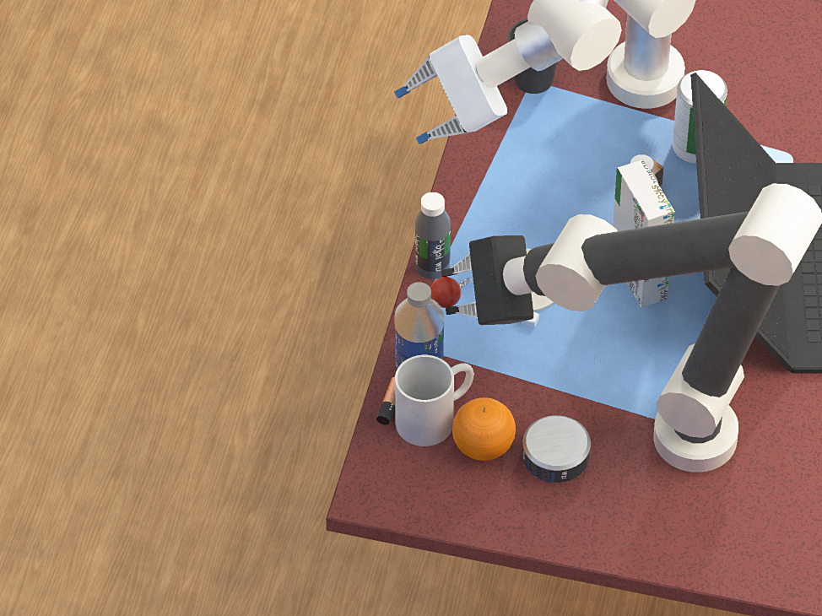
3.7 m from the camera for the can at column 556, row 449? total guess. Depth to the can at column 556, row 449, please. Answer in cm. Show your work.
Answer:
True size ≈ 8.4 cm
Edges: (522, 448), (590, 448)
Size in the image = 590 − 522 = 68 px
Focal length ≈ 3360 px
Distance = focal length × true size ÷ size in the image = 3360 × 8.4 ÷ 68 = 415.1 cm
